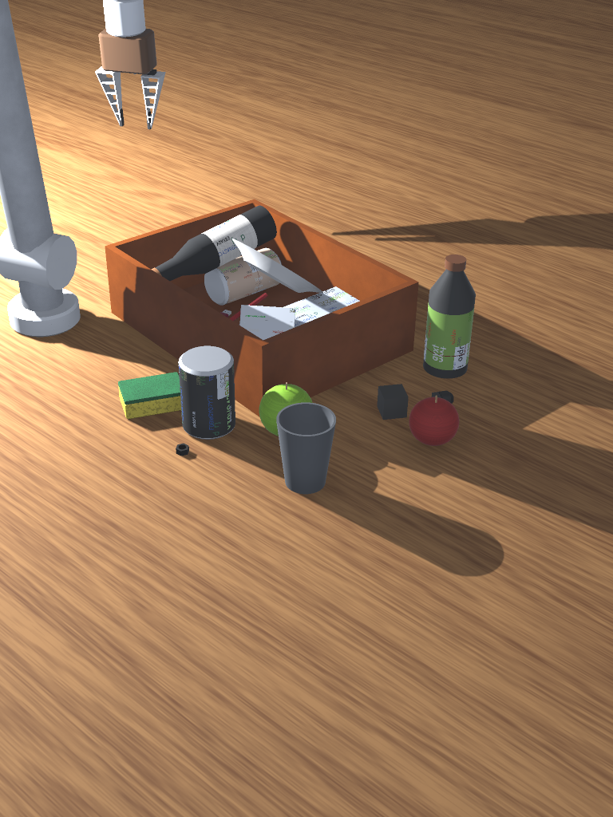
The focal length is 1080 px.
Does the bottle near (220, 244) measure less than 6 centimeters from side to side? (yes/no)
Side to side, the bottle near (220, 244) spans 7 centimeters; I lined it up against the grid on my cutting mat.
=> No
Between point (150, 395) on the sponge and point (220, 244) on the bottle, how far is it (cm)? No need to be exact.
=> It comes to 40 centimeters.
